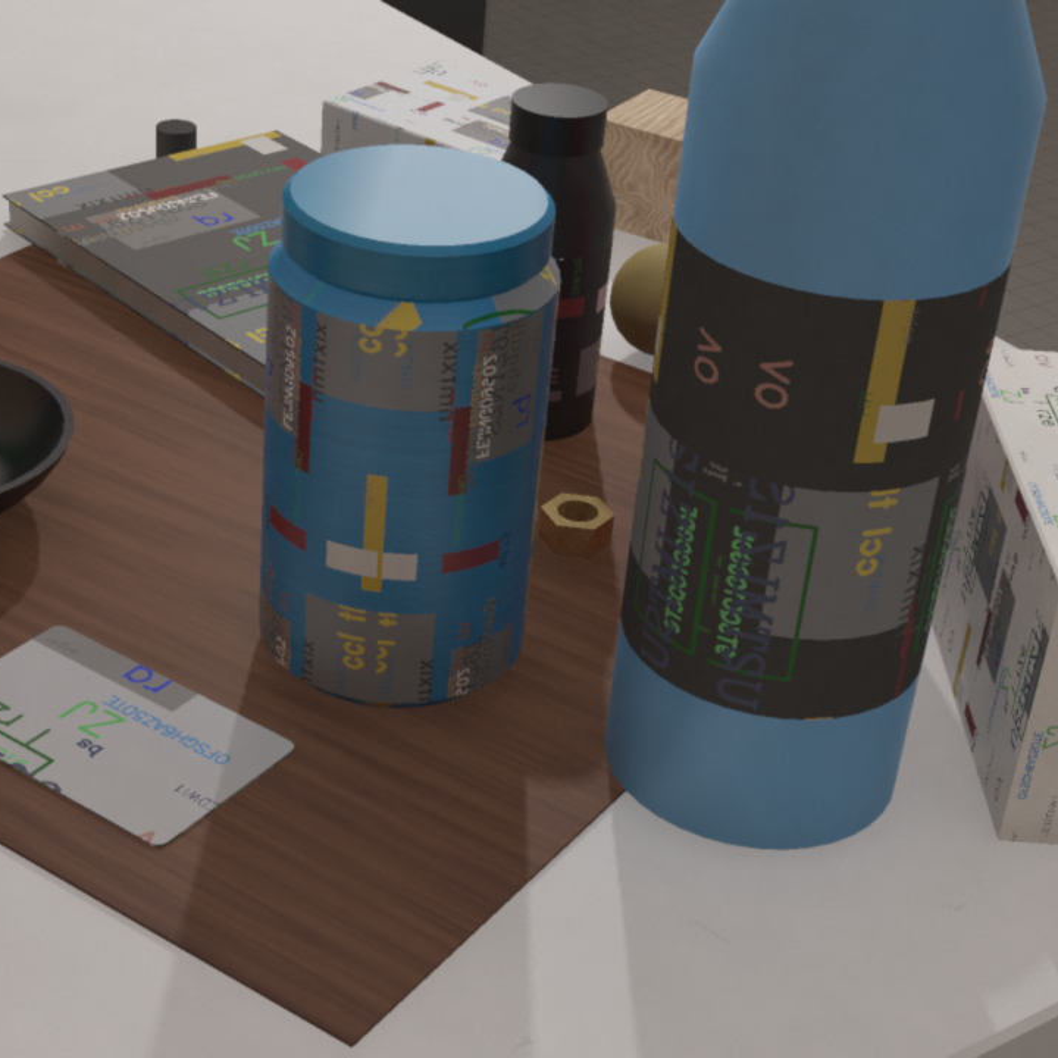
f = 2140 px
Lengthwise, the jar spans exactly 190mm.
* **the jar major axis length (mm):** 190
